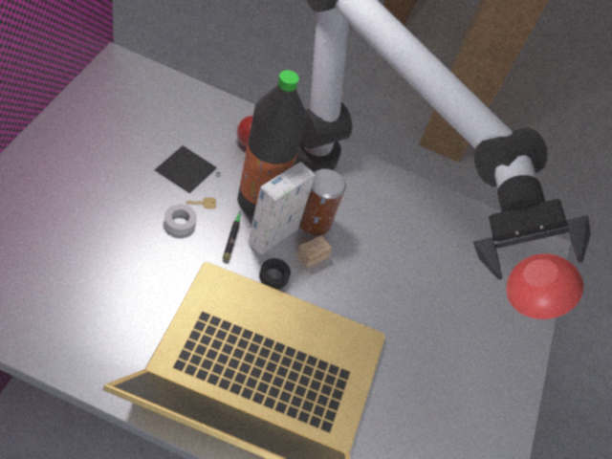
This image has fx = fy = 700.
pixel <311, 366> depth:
114 cm
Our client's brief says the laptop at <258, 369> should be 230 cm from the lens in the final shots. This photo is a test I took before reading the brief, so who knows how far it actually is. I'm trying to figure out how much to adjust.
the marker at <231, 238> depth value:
125.6 cm
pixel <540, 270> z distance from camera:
93.8 cm
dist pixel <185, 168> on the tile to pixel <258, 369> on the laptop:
43.4 cm
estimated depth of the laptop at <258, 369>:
111.8 cm
